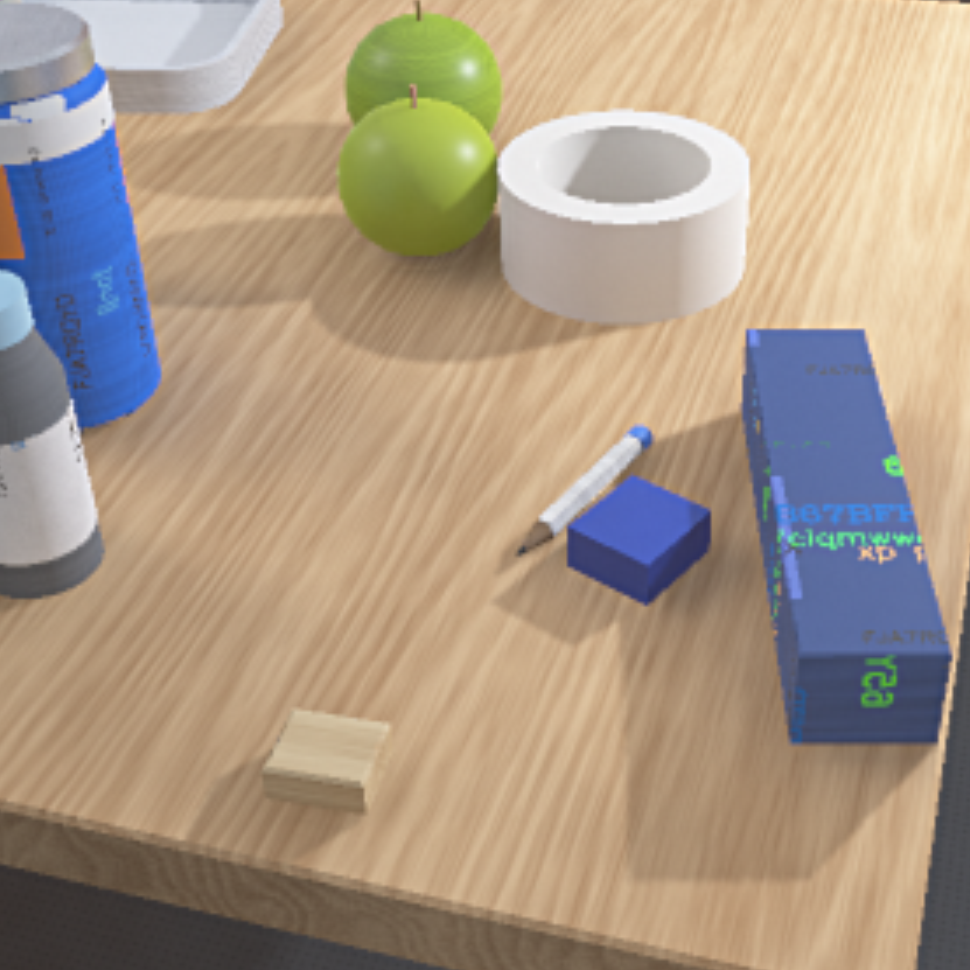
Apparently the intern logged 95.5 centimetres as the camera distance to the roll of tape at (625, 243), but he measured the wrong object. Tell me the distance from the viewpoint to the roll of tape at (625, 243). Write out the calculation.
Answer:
Physical size ≈ 10.2 cm
Endpoints: (502, 218), (744, 218)
Size in pixels = 744 - 502 = 242 px
Focal length ≈ 1650 px
Distance from the camera = focal length * physical size / size in pixels = 1650 * 10.2 / 242 = 69.5 cm
